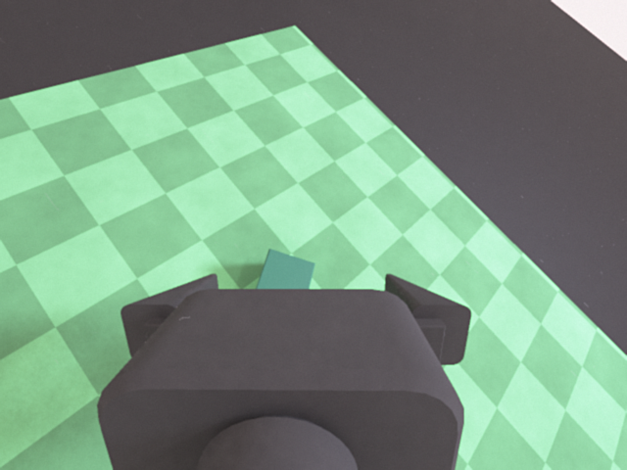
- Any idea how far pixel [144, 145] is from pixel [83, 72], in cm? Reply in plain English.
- Estimated: 128.1cm.
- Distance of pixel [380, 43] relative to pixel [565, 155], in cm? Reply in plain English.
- My estimate is 141.5cm.
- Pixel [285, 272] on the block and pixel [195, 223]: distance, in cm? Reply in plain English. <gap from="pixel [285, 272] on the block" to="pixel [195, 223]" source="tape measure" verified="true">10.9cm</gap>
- I get 10.9cm.
